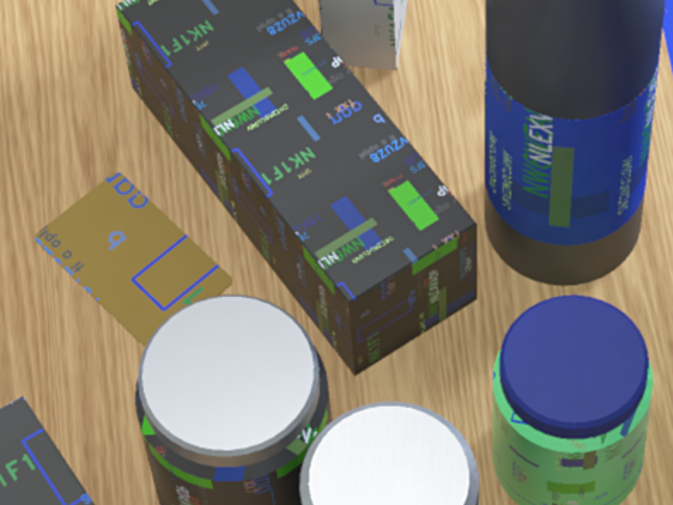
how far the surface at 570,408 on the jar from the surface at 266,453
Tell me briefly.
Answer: Estimated: 129mm.
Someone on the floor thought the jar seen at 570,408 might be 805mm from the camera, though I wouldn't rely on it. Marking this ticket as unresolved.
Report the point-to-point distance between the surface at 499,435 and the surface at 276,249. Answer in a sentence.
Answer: I'd say 149mm.
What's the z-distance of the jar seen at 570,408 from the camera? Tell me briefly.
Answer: Looks like 1139mm.
